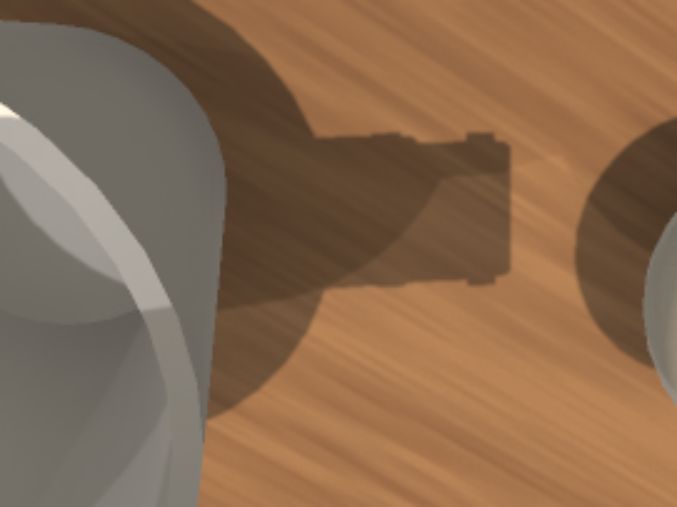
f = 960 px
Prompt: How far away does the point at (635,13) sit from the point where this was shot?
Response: The point at (635,13) has a depth from the camera of 16.2 centimetres.

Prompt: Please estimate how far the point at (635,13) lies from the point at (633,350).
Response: The direct distance between the point at (635,13) and the point at (633,350) works out to 6.6 centimetres.

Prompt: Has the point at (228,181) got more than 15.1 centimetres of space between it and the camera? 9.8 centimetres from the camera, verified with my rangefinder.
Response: nope

